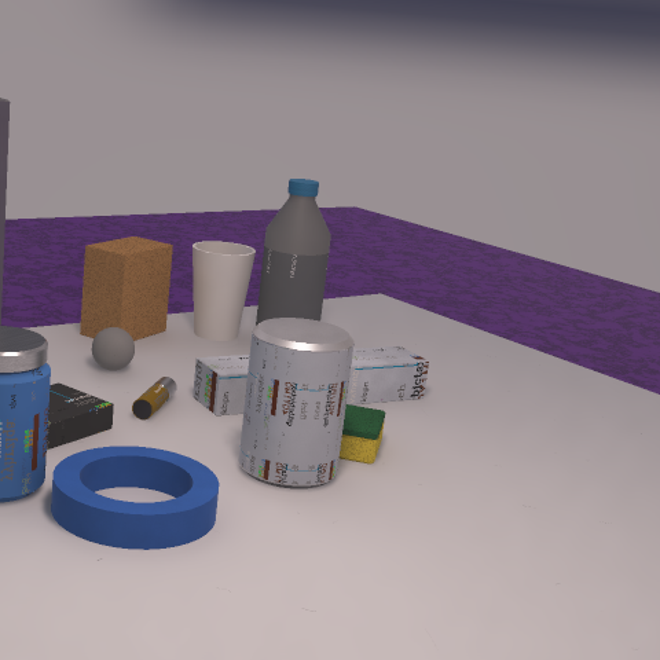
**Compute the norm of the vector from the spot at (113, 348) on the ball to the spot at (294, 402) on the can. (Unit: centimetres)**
Approximately 26.7 centimeters

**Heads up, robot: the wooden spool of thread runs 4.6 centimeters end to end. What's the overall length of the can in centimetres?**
Approximately 12.3 centimeters

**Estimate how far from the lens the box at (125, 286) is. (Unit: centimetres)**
Approximately 110 centimeters

